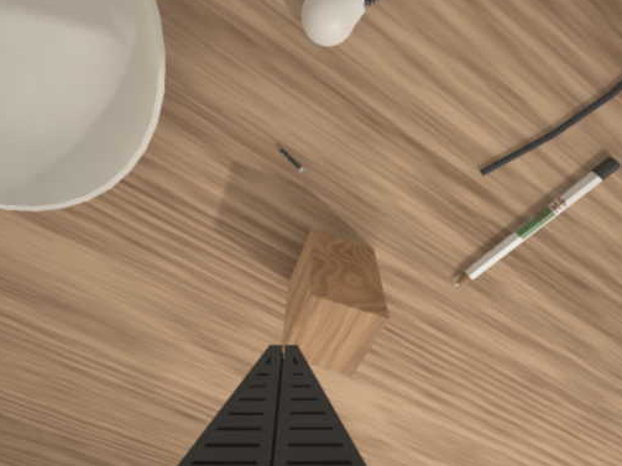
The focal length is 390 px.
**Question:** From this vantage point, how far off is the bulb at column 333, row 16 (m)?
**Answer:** Looks like 0.177 metres.

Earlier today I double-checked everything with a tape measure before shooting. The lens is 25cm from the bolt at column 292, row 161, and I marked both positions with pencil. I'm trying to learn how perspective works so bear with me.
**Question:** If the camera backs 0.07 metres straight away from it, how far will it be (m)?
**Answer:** That would be 0.32 metres.

